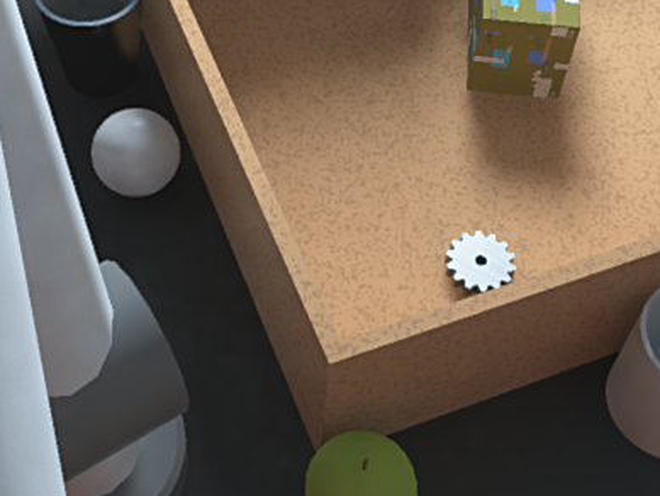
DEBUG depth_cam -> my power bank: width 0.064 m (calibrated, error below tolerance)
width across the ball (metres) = 0.054
